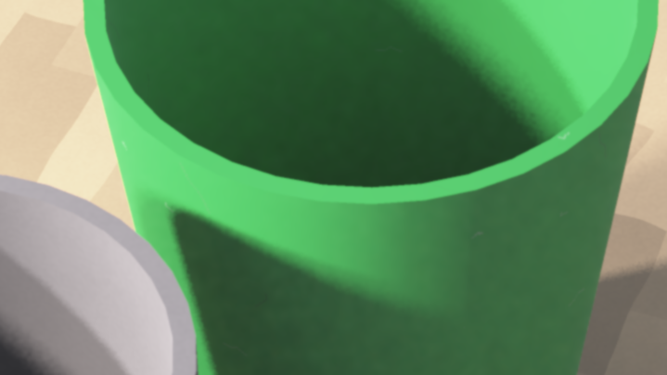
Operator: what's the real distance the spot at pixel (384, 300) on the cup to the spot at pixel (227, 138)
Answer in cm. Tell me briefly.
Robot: Roughly 7 cm in a straight line.
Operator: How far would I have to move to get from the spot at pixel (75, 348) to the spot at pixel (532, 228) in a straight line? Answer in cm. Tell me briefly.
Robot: About 6.6 cm.
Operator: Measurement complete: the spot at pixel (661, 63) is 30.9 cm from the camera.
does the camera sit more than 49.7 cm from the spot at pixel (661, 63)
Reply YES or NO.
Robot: NO
